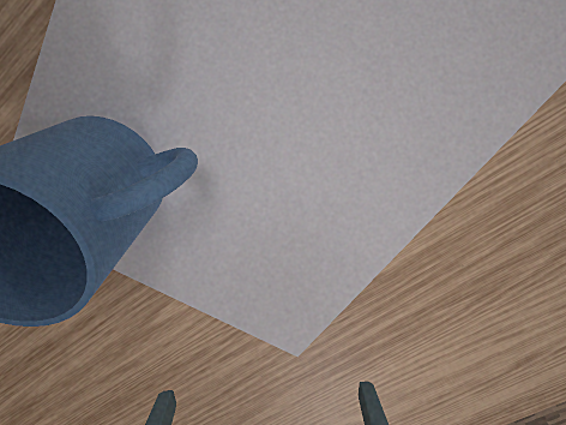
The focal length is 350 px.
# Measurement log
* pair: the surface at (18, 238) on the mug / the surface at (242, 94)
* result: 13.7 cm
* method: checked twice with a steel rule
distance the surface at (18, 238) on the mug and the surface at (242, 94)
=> 13.7 cm
